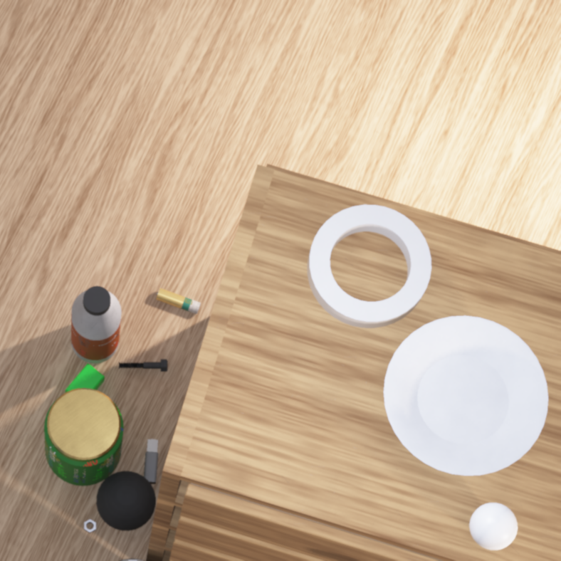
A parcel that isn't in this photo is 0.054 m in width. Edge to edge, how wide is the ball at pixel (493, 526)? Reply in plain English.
Close to 0.04 m.
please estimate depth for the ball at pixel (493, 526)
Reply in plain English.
2.27 m from the camera.
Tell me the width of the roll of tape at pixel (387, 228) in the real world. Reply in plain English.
My estimate is 0.11 m.
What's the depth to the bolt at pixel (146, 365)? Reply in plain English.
I'd estimate 2.88 m.
